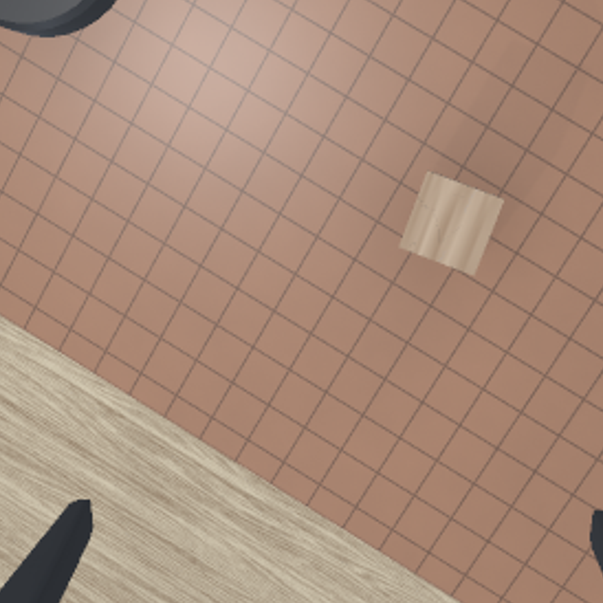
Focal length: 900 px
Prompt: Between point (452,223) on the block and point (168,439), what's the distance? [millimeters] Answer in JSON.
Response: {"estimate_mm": 1129}

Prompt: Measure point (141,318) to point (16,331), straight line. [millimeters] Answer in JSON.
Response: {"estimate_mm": 1092}

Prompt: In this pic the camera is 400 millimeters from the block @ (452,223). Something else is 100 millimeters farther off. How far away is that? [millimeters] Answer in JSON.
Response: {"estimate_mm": 500}

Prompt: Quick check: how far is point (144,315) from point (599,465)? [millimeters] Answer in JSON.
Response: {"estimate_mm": 242}

